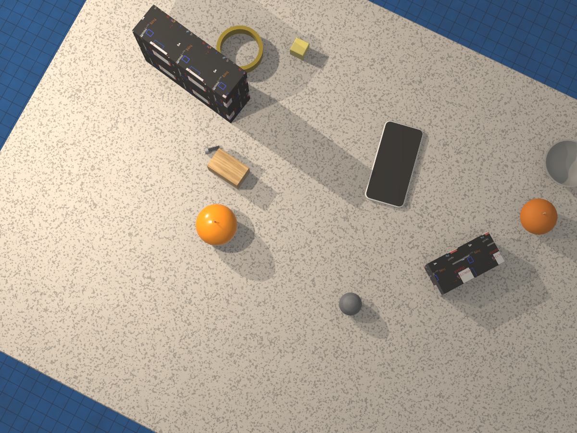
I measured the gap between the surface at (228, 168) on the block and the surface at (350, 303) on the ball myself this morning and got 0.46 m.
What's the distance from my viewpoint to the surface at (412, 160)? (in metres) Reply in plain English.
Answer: 2.3 m from the camera.
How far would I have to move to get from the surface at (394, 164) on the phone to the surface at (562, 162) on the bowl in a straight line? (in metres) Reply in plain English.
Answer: I get 0.44 m.
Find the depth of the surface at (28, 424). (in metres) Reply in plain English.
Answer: 3.36 m from the camera.
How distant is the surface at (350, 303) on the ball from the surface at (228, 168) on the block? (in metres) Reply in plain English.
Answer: It's 0.46 m.
